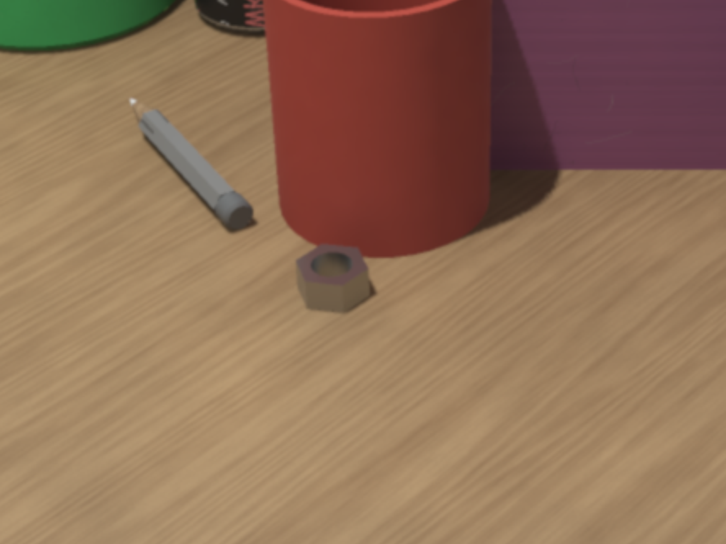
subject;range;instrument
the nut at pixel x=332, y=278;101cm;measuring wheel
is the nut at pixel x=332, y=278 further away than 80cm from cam Yes.
